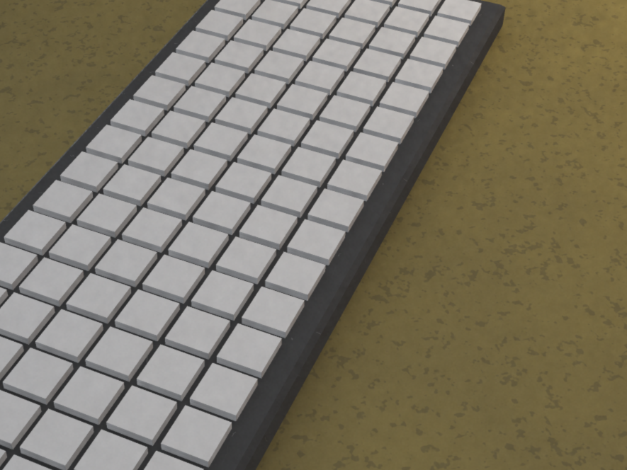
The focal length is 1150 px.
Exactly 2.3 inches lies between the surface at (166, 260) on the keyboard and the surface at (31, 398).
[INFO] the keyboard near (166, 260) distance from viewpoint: 13 inches
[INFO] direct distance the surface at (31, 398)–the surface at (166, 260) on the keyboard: 2.3 inches
